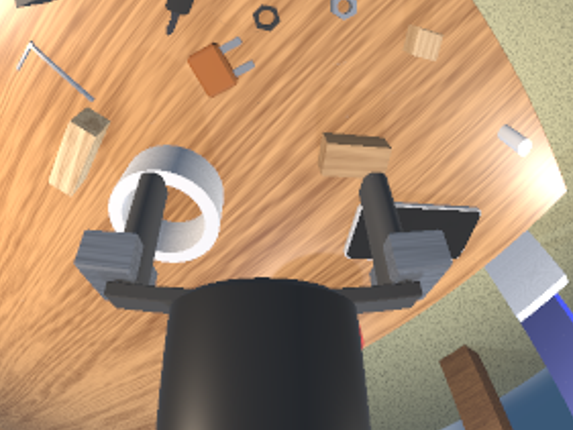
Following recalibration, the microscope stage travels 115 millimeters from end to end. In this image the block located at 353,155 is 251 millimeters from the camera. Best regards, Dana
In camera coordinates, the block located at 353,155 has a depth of 251 millimeters.
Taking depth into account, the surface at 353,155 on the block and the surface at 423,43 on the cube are 93 millimeters apart.
